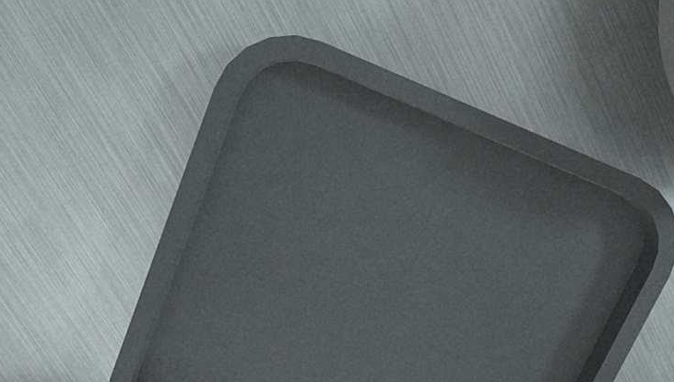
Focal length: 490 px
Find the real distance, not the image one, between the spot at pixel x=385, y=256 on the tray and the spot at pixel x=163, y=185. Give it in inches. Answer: approx. 3 inches
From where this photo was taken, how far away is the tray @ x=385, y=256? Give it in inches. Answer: approx. 7 inches
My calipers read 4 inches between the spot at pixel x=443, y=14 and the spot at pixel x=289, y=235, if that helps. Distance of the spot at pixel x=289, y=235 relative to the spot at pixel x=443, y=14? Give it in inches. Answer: 4 inches
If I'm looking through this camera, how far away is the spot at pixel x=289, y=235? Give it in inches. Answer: approx. 8 inches
